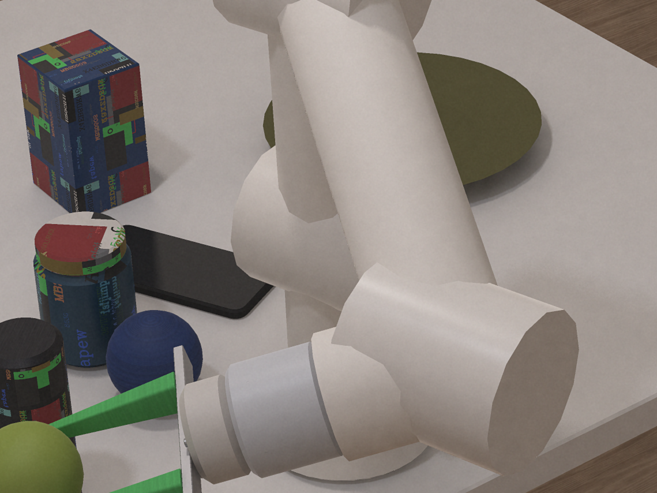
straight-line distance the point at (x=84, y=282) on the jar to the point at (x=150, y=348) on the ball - 0.08 m
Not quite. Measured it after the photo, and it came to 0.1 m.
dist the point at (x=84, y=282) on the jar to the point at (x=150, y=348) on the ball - 0.1 m
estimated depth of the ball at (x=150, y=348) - 2.01 m
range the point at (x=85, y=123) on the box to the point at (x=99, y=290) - 0.27 m
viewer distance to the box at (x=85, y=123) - 2.28 m
